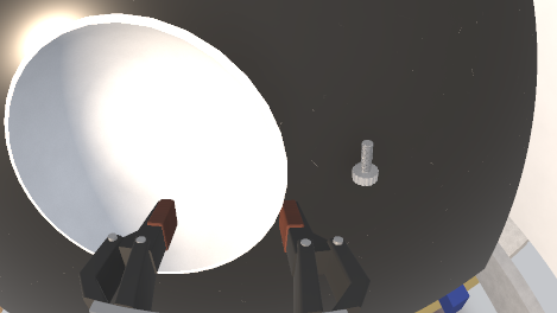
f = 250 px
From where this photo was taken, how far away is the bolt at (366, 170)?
Estimated at 170 millimetres.
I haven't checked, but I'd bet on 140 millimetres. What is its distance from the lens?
About 170 millimetres.
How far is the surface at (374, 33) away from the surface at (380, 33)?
Straight line: 4 millimetres.
